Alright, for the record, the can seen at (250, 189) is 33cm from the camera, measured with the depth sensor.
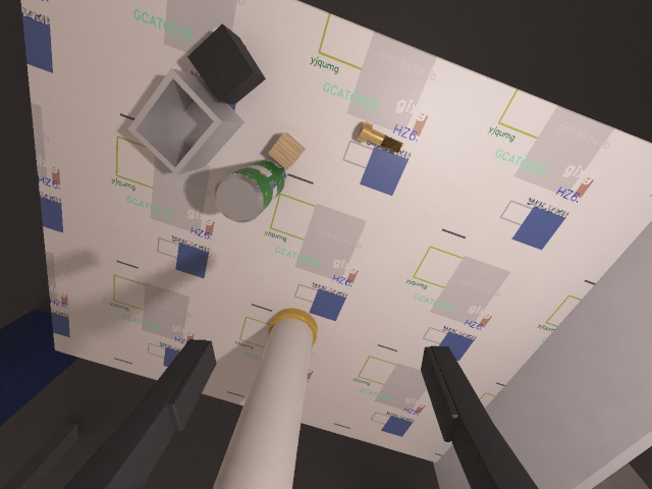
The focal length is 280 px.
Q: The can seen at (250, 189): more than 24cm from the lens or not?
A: yes
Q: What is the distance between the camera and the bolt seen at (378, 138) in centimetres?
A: 41.9
